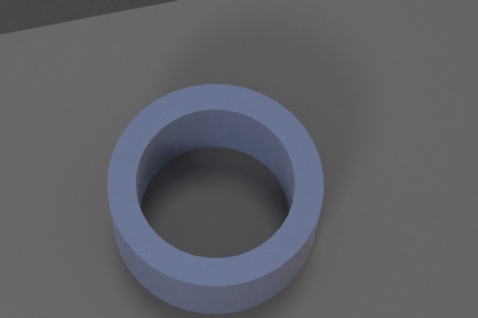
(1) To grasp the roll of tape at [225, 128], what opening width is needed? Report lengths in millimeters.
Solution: 101
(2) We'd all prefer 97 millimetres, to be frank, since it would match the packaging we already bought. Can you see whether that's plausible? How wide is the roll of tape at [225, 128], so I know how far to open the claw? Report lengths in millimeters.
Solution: 101
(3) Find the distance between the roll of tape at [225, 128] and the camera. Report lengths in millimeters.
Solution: 714
